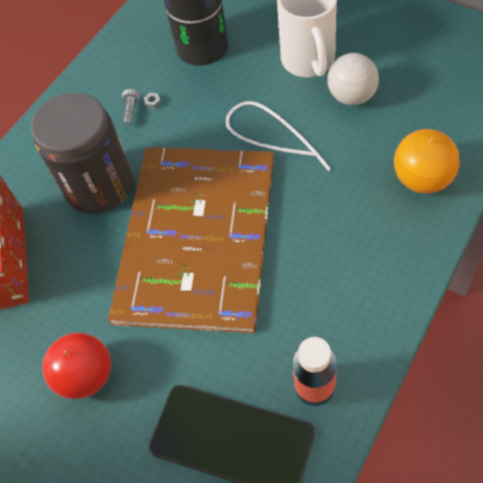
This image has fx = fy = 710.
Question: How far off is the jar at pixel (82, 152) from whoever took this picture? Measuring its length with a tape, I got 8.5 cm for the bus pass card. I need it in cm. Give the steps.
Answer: Physical size ≈ 14.9 cm
Endpoints: (55, 97), (111, 209)
Size in pixels = √((111 − 55)² + (209 − 97)²) = 125 px
Distance = focal length × physical size / size in pixels = 710 × 14.9 / 125 = 84.6 cm
